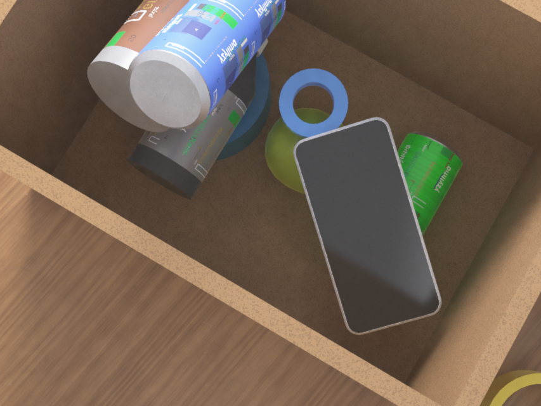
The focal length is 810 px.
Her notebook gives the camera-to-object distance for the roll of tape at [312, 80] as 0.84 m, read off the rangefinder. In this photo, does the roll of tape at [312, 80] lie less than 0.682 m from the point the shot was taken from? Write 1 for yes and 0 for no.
0

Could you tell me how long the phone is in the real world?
0.211 m

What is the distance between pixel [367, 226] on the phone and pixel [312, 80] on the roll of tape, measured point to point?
0.161 m

